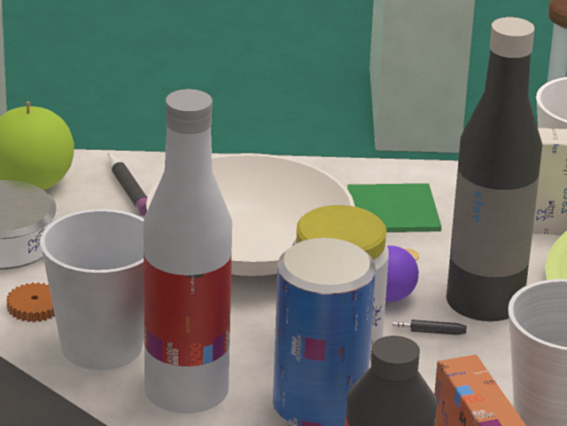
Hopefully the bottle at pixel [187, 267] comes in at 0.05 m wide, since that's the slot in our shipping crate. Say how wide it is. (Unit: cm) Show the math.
Depth ≈ 133.7 cm
Endpoints: (143, 251), (231, 251)
Size in pixels = 231 - 143 = 88 px
Focal length ≈ 1990 px
Actual size = depth × size in pixels / focal length = 133.7 × 88 / 1990 = 5.9 cm
